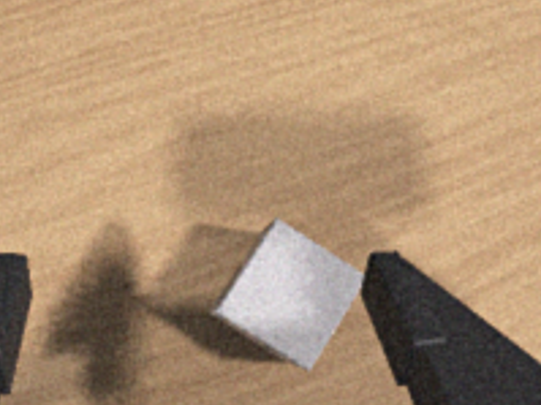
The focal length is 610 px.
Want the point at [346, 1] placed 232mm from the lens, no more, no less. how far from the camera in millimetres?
Roughly 219mm.
